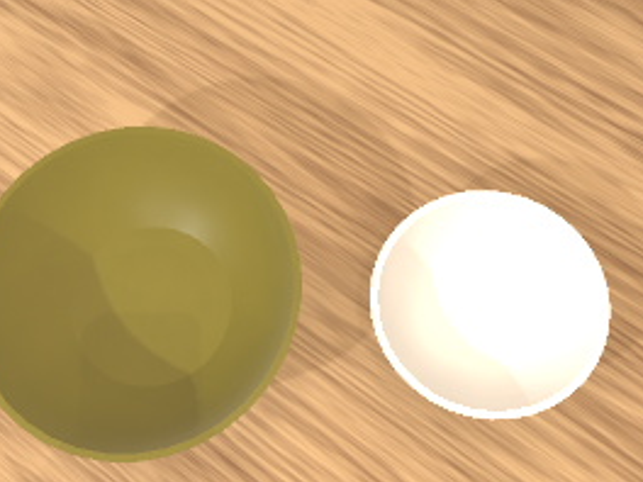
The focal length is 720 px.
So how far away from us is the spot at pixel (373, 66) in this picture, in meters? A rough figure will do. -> about 0.35m
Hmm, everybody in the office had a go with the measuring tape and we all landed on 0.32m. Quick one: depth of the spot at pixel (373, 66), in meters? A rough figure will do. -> 0.32m
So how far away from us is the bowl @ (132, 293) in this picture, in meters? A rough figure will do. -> about 0.29m
